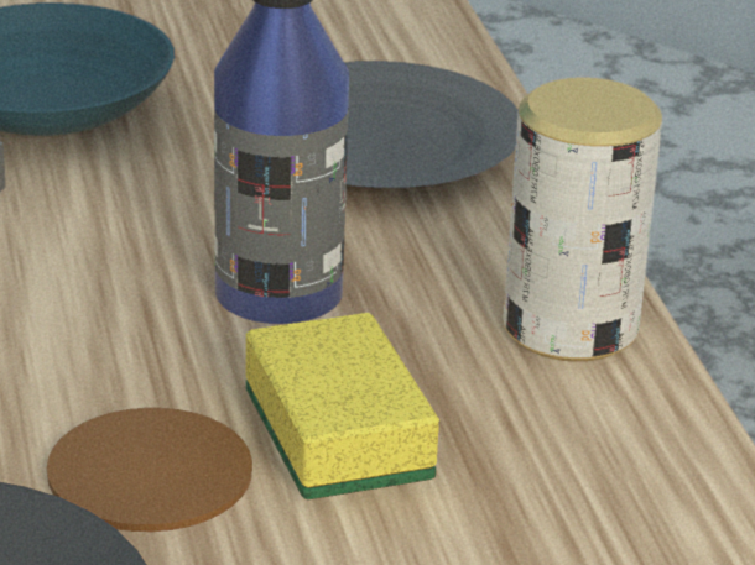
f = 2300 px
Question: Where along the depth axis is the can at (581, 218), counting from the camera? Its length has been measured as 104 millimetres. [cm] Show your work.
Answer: Real size = 10.4 cm (your figure)
Opposite edges: (563, 360), (594, 78)
Apparent size = sqrt((594 - 563)^2 + (360 - 78)^2) = 284 px
Distance from the camera = focal length * real size / apparent size = 2300 * 10.4 / 284 = 84.2 cm
